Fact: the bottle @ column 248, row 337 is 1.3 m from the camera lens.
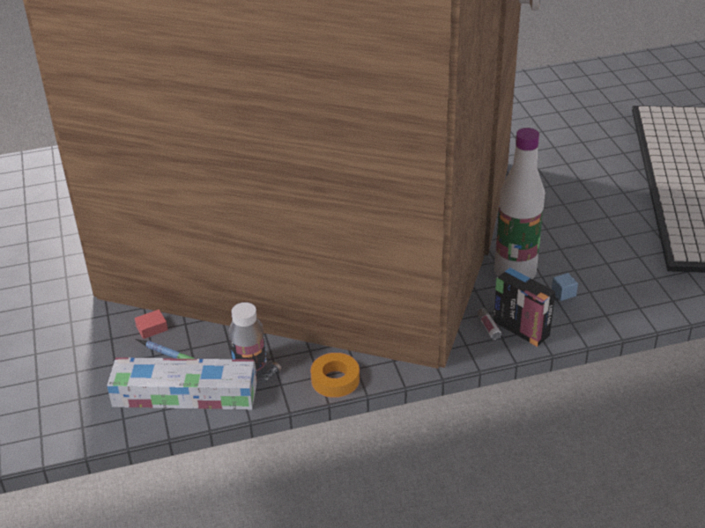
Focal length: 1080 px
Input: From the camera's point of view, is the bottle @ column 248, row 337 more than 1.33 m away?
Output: No.
